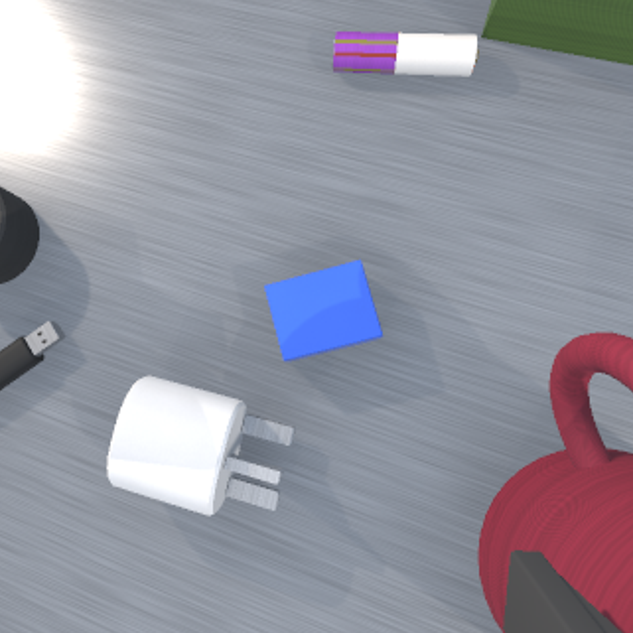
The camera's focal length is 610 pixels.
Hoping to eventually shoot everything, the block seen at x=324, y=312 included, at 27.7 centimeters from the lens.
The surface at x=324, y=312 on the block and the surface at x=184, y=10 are 14.1 centimeters apart.
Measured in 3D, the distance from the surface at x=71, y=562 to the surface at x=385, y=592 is 11.3 centimeters.
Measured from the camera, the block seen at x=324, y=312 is 20.8 centimeters away.
